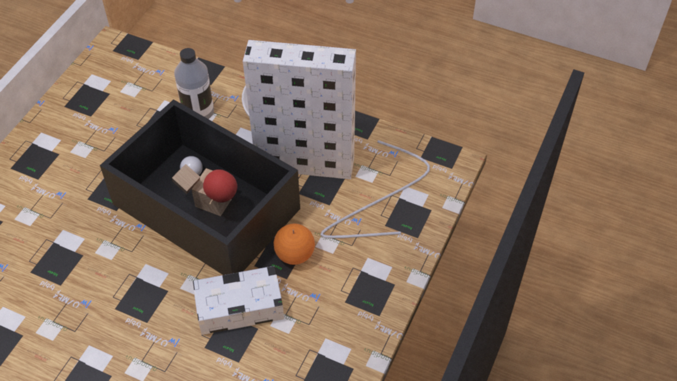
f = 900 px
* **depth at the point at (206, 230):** 1.55 m
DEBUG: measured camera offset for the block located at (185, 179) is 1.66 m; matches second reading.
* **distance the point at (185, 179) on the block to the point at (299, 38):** 1.4 m
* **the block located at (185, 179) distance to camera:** 1.66 m
